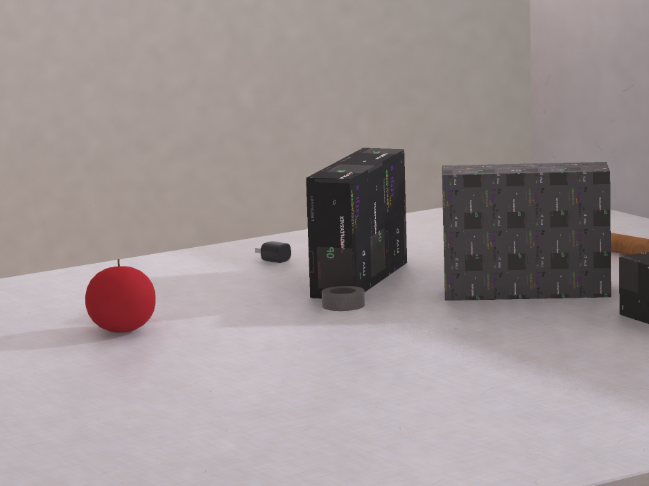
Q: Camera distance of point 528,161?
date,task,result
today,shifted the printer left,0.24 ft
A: 21.1 ft
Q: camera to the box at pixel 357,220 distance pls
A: 9.7 ft
